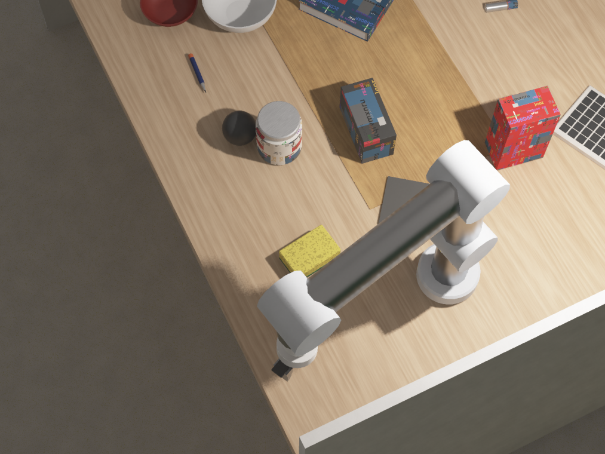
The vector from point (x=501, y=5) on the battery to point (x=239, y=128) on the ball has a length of 61 centimetres.
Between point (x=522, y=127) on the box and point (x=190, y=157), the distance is 62 centimetres.
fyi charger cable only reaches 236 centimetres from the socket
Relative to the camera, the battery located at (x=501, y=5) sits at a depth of 238 centimetres.
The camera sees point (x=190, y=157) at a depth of 225 centimetres.
